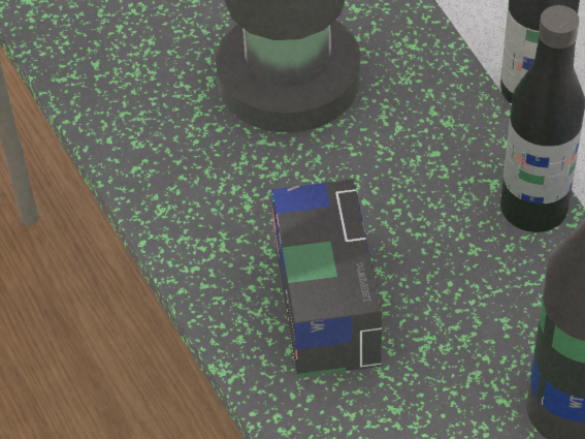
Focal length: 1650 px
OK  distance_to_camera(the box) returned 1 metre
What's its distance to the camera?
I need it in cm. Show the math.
Depth: about 100.0 cm, as given
Answer: 100.0 cm
